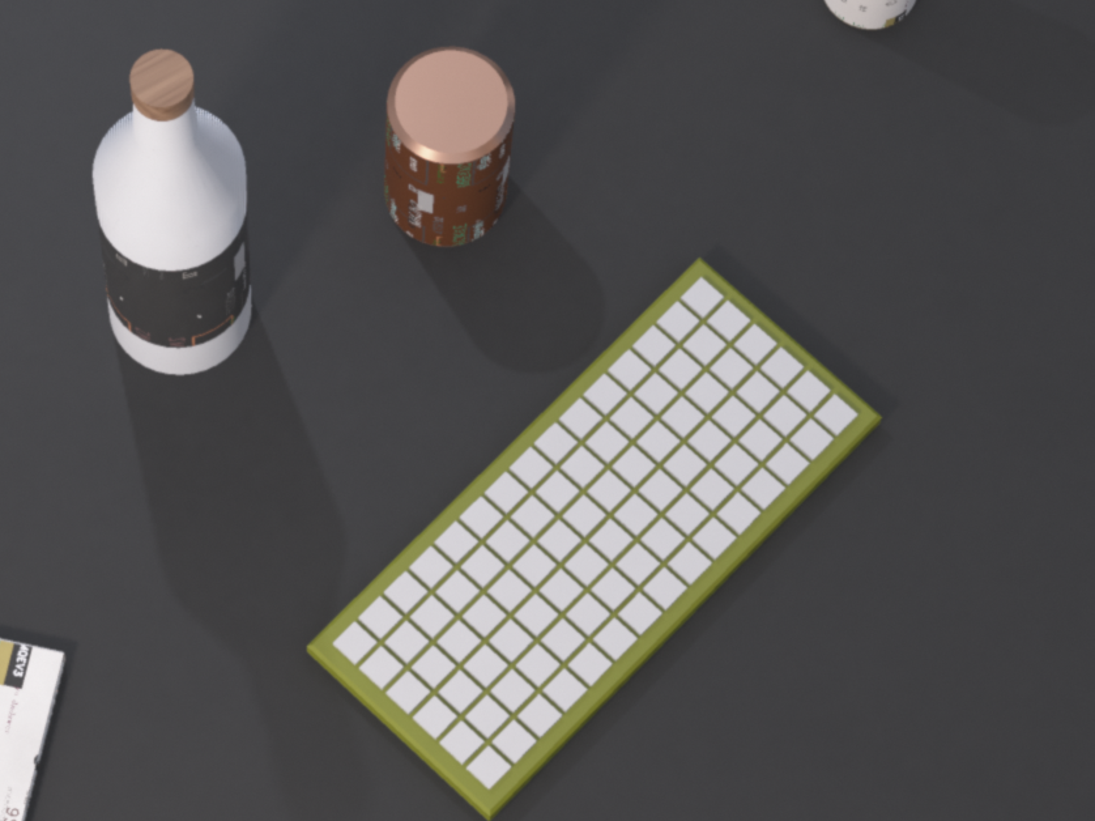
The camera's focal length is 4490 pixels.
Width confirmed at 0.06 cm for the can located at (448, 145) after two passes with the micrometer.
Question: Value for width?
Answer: About 0.06 m, going by the photo. Is 0.06 cm a typo?

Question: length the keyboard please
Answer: about 0.3 m

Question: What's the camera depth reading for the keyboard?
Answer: about 2.34 m

